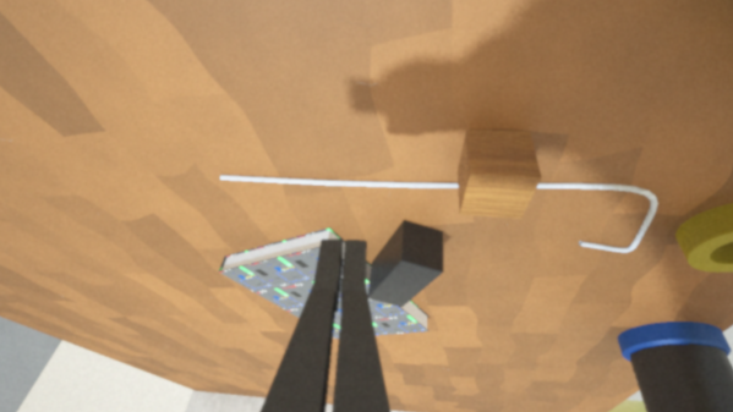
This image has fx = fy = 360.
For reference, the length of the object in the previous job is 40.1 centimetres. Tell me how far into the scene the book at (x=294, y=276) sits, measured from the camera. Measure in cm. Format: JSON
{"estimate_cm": 33.6}
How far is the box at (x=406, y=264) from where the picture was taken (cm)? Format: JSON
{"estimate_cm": 25.3}
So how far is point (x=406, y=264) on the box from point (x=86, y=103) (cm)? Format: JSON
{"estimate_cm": 23}
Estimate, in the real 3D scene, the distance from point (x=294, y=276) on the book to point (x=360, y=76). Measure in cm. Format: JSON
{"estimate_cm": 21.5}
